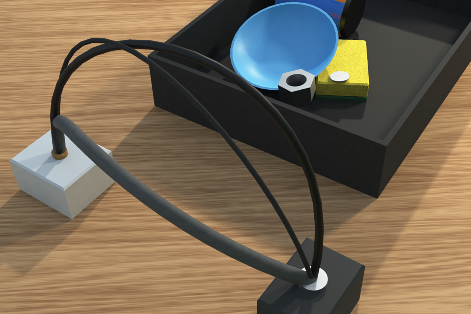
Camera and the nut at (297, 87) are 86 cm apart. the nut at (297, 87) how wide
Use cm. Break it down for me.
Distance = 86.0 cm (given)
Edges: (278, 91), (315, 82)
Span in pixels = √((315 - 278)² + (91 - 82)²) = 38 px
Focal length ≈ 660 px
True span = distance · span in pixels / focal length = 86.0 · 38 / 660 = 5.0 cm
